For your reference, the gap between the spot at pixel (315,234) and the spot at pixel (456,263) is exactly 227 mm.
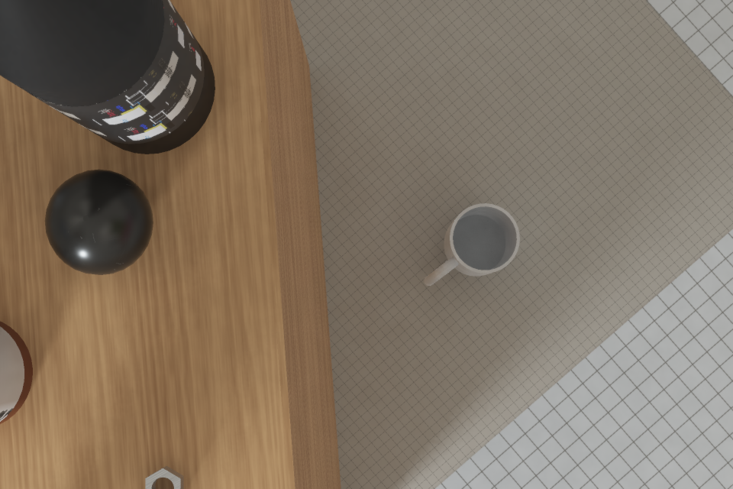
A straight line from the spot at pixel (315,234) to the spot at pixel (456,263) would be 227 mm long.
